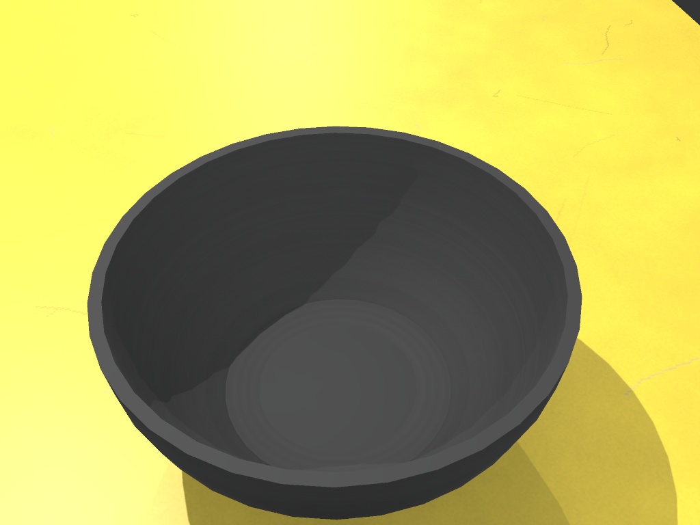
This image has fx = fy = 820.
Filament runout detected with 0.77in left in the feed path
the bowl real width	4.1in
